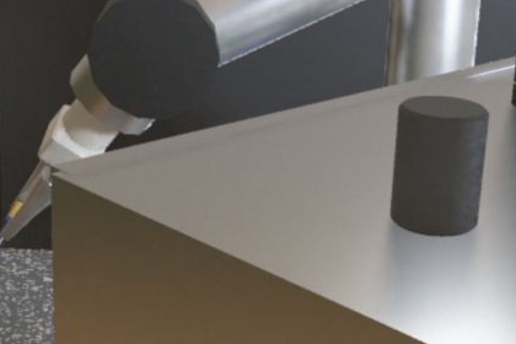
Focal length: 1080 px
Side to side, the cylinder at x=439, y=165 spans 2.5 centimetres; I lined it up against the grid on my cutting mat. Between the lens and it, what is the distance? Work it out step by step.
Physical size = 2.5 cm, as given
Edges: (394, 162), (482, 170)
Size in the image = √((482 - 394)² + (170 - 162)²) = 88 px
Distance from the camera = focal length · physical size / size in the image = 1080 · 2.5 / 88 = 30.7 cm
